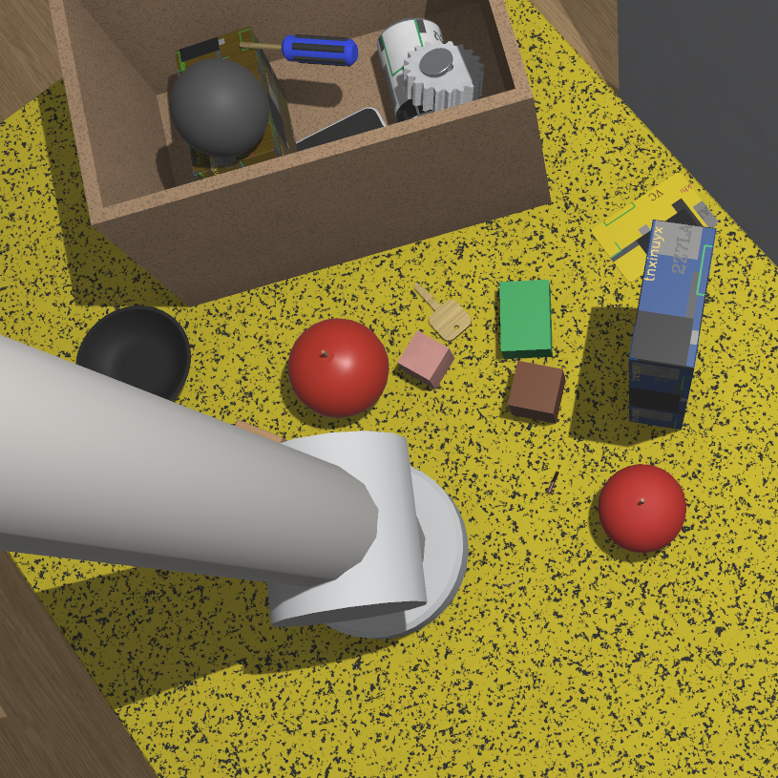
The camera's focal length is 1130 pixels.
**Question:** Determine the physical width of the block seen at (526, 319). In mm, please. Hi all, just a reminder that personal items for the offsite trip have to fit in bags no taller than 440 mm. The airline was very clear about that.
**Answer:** 38

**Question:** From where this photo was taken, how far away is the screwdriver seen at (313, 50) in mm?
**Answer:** 835

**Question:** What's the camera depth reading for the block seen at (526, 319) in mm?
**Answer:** 854

